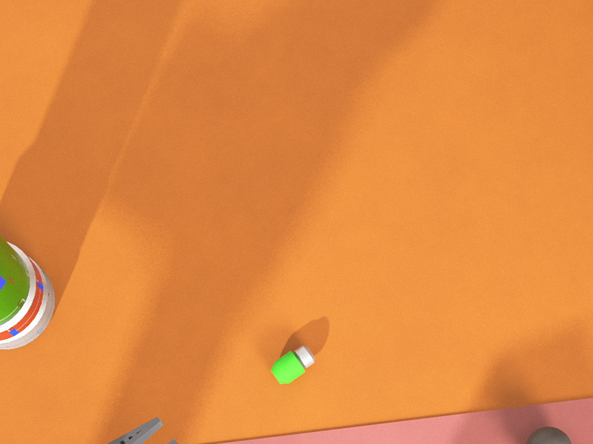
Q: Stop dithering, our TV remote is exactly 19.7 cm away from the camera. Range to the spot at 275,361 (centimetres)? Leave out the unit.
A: 111.2
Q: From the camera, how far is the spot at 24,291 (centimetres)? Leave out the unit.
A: 106.9
